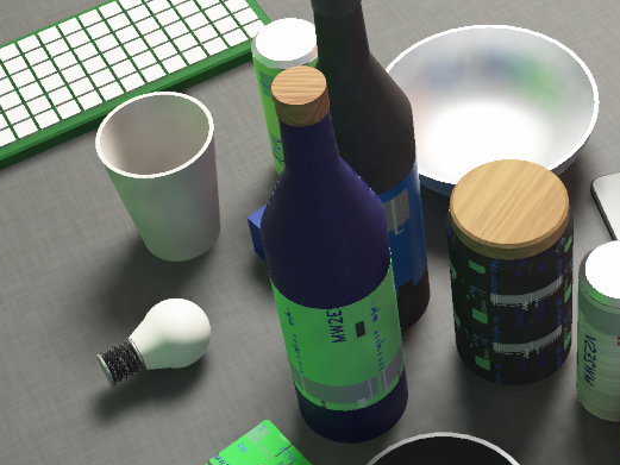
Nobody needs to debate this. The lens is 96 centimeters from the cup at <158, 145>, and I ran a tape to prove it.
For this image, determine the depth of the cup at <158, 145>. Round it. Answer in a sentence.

It's 96 centimeters away.

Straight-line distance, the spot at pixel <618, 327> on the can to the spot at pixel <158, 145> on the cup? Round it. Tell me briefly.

Straight line: 33 centimeters.

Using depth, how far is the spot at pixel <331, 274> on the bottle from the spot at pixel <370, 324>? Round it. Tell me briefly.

Straight line: 5 centimeters.

